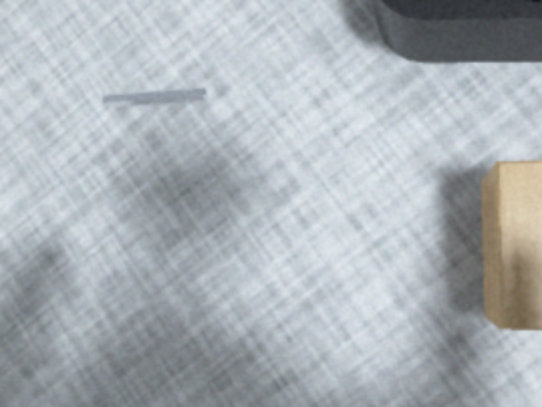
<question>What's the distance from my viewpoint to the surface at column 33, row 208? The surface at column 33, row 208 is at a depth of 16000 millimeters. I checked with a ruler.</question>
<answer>I think there's been a mix-up: it looks like 210 millimeters, not 16000 millimeters.</answer>
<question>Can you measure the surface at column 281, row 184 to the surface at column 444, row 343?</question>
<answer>64 millimeters.</answer>
